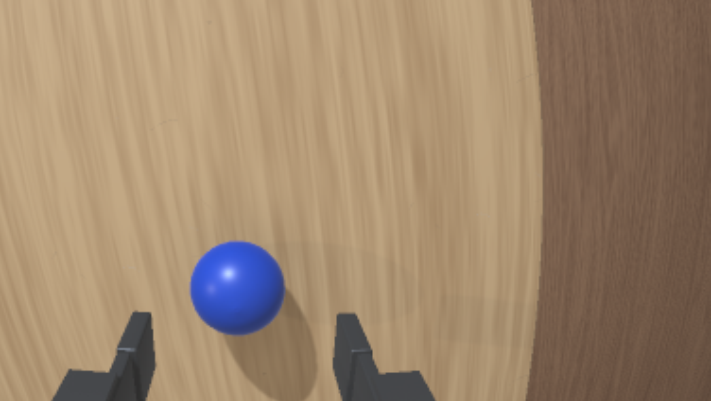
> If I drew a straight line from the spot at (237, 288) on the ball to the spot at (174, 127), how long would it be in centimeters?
It comes to 7.9 centimeters.
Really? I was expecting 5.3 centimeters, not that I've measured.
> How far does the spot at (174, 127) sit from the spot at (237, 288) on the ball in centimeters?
That's roughly 7.9 centimeters.
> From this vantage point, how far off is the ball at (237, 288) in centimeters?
19.6 centimeters or so.
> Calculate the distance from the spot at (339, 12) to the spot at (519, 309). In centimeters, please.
It's about 19.1 centimeters.
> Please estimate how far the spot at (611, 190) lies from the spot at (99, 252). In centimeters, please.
Roughly 104 centimeters.
